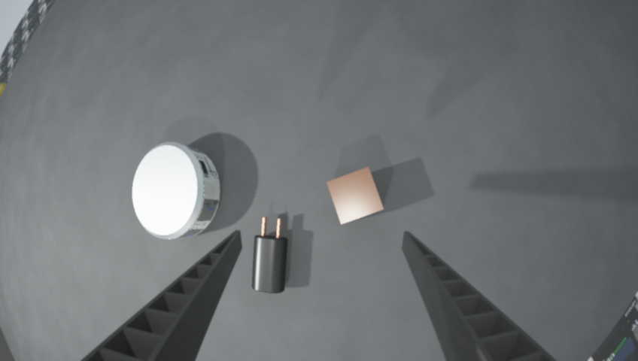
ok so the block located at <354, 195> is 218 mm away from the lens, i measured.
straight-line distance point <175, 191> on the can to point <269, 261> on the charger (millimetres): 106
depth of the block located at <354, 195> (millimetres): 218
